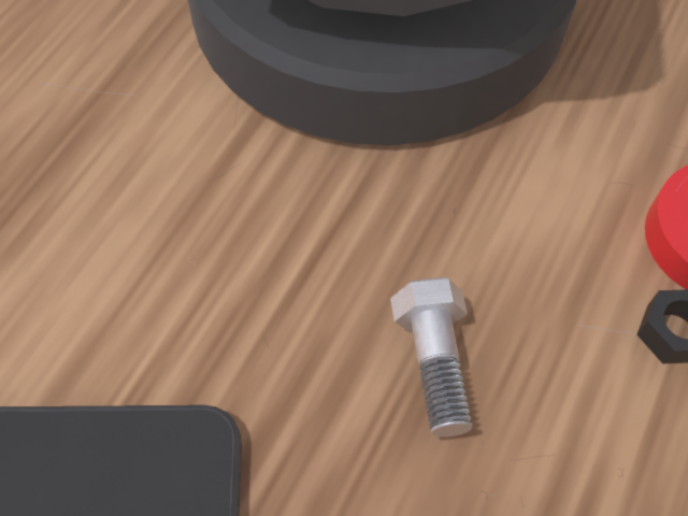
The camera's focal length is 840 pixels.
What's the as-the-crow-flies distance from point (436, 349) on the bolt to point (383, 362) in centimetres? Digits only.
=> 2.1
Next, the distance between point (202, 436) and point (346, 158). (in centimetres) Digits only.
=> 10.7
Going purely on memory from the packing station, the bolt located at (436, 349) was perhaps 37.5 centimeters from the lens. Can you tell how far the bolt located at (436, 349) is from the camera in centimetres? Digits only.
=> 23.5
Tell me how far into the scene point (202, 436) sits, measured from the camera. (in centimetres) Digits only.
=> 22.9
